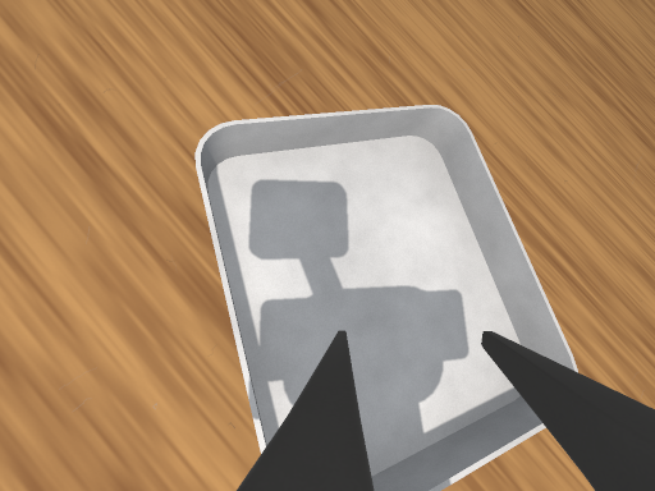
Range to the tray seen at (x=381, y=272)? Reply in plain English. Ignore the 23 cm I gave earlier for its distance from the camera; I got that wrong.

Looks like 17 cm.

